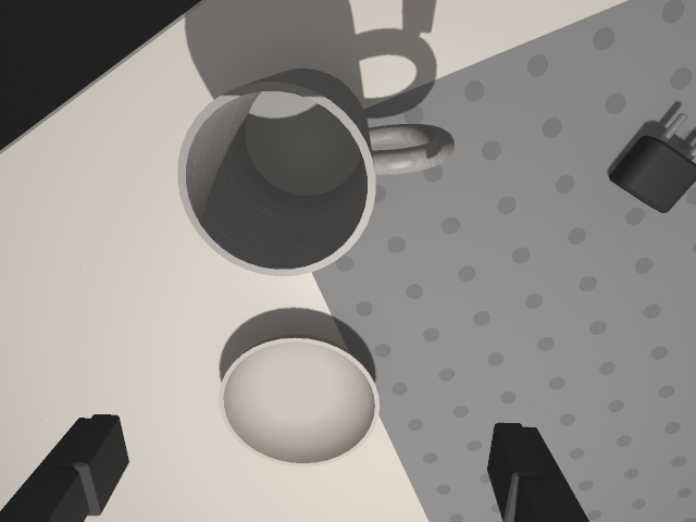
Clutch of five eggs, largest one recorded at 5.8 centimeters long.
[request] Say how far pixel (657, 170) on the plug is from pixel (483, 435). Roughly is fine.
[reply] About 22 centimeters
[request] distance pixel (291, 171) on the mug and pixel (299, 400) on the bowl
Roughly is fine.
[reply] About 17 centimeters
